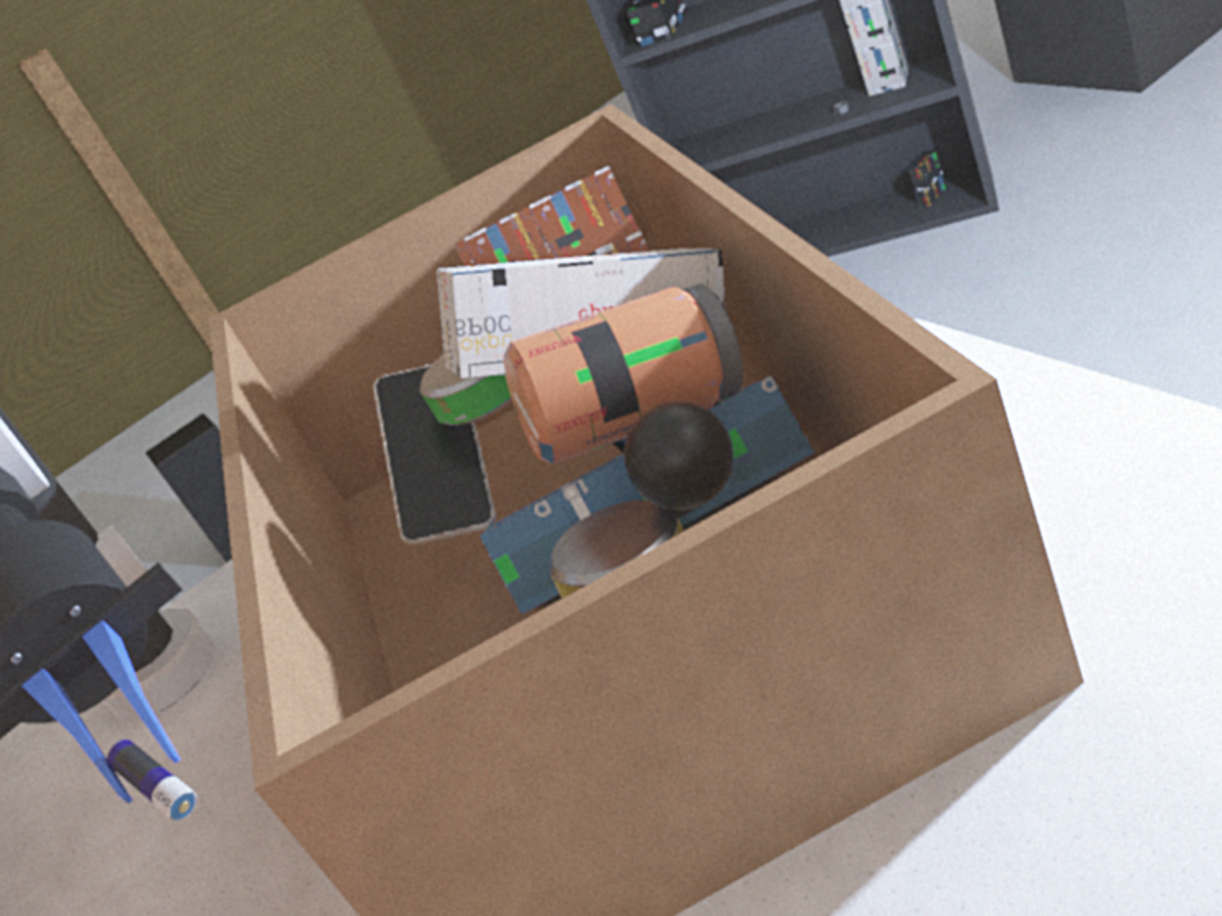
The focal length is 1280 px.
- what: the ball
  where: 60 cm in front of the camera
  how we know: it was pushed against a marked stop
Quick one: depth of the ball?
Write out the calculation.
Distance ~ 60.0 cm (from the question)
So the depth is 60.0 cm.
